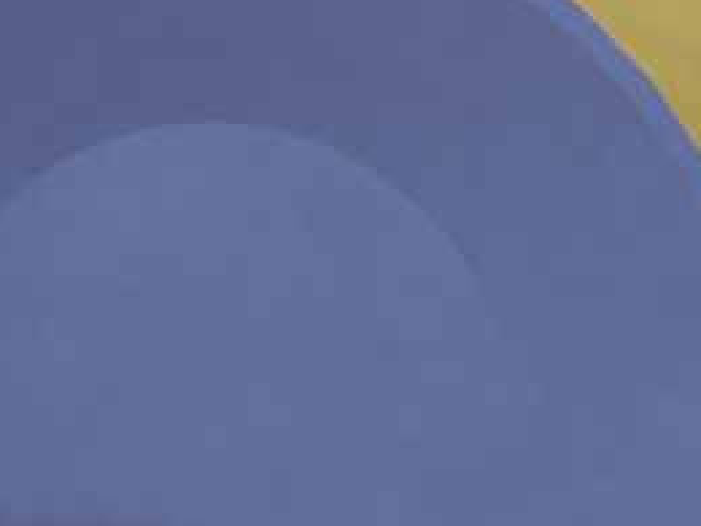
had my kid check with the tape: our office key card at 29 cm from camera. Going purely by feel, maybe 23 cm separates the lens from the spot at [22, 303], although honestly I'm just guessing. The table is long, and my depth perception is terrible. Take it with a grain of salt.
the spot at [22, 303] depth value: 16 cm
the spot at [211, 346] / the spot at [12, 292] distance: 3 cm
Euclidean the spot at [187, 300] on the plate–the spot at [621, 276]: 6 cm
